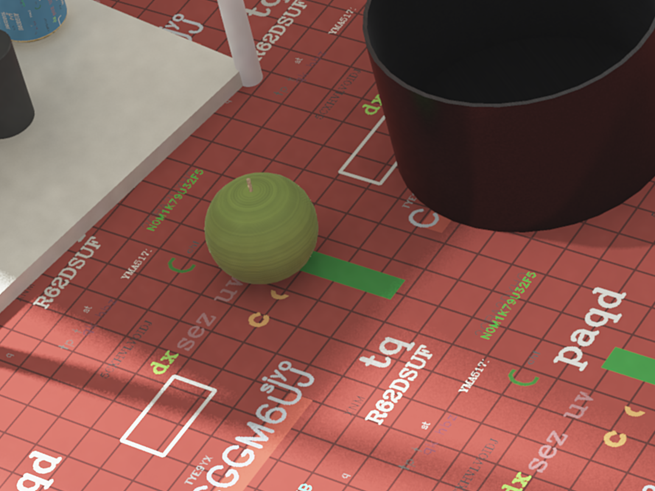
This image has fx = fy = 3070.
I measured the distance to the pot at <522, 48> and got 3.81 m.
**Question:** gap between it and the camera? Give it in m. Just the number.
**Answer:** 3.81

